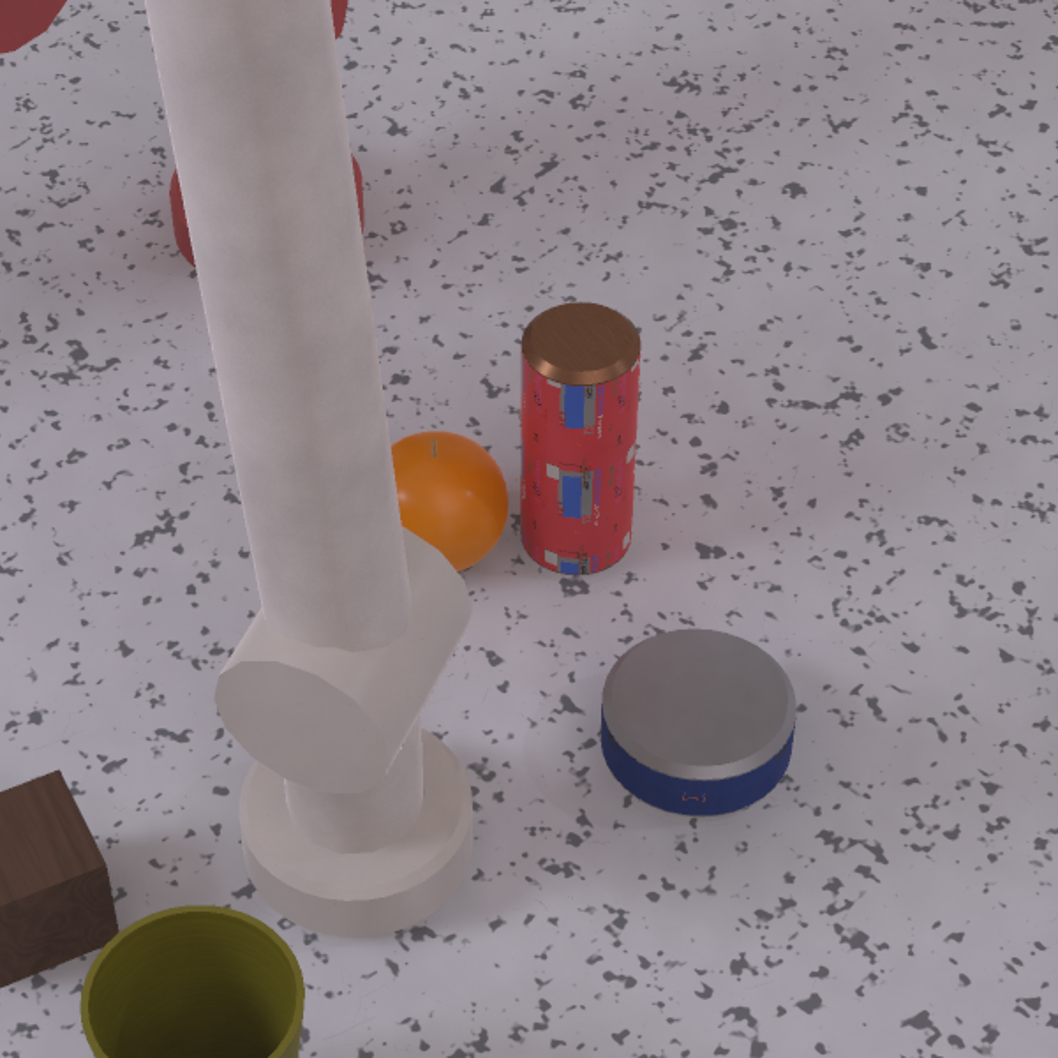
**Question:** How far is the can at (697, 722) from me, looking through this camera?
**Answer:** 1180 mm

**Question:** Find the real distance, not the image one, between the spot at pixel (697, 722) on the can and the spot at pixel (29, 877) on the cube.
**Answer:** 296 mm

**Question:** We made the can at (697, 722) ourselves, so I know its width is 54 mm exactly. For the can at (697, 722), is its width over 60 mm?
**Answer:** nope

